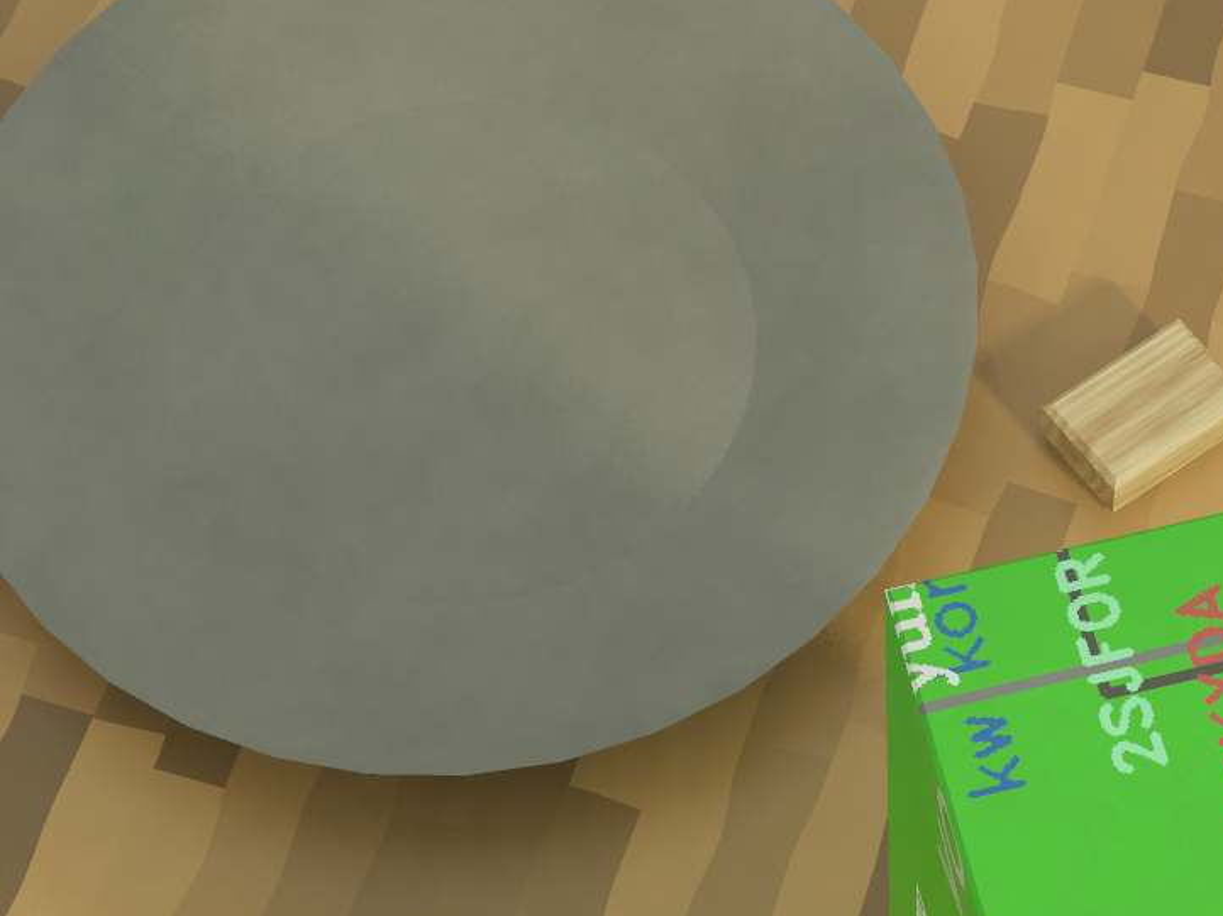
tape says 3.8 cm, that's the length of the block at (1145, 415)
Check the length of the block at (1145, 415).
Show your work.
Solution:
Real size = 3.8 cm (your figure)
So the length is 3.8 cm.
